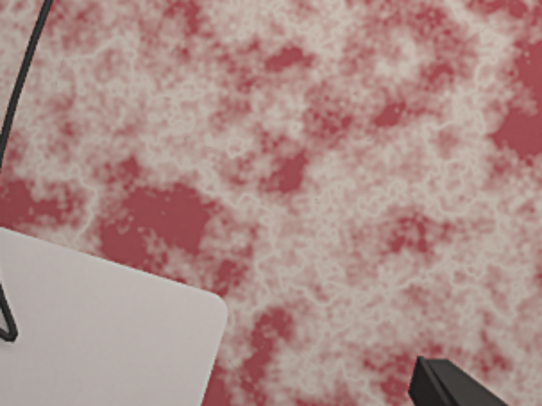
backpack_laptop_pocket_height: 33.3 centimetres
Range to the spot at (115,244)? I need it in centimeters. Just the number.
35.2

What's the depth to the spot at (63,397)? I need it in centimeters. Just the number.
33.8

